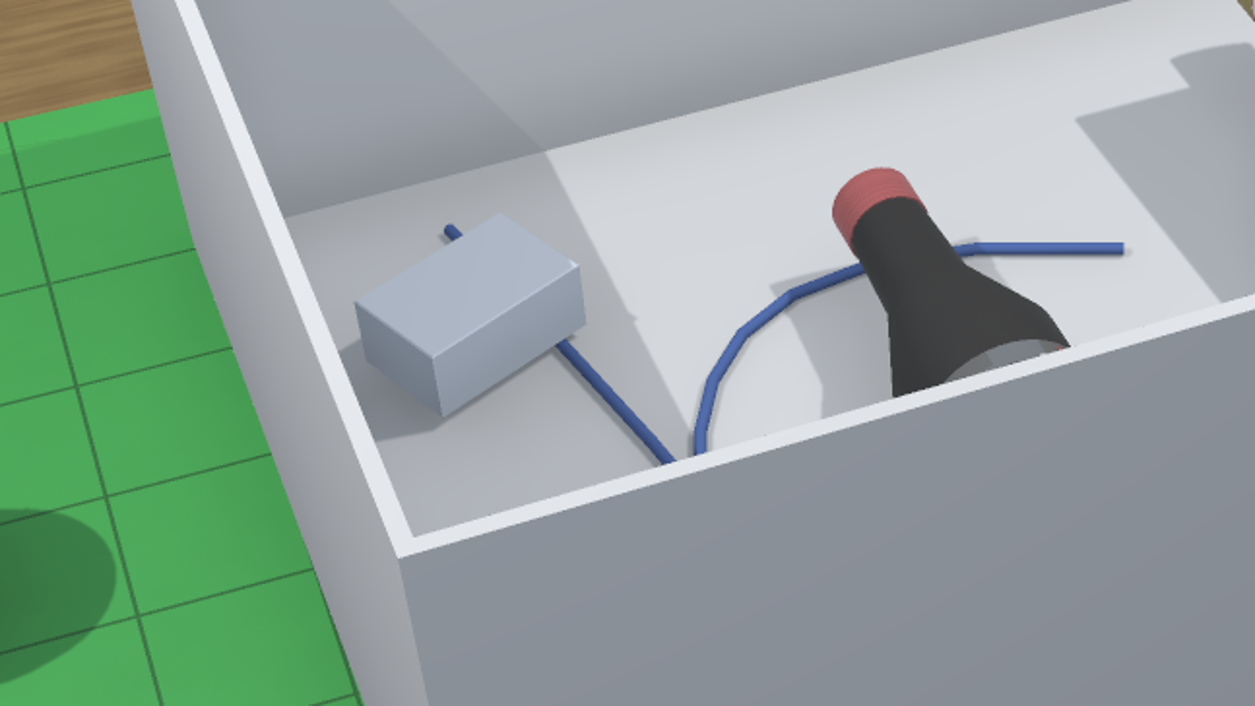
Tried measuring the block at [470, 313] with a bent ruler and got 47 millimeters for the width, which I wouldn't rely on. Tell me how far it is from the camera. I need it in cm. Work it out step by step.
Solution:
Actual span ≈ 4.9 cm
Edge pixels: (434, 253), (510, 372)
Apparent span = √((510 - 434)² + (372 - 253)²) = 141 px
Focal length ≈ 2790 px
Depth = focal length · actual span / apparent span = 2790 · 4.9 / 141 = 97.0 cm
